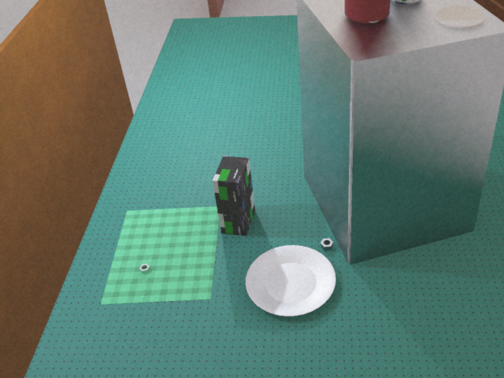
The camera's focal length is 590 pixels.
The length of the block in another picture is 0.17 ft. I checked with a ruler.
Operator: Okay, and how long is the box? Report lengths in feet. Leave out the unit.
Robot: 0.6
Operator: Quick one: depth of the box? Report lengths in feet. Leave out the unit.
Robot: 4.4
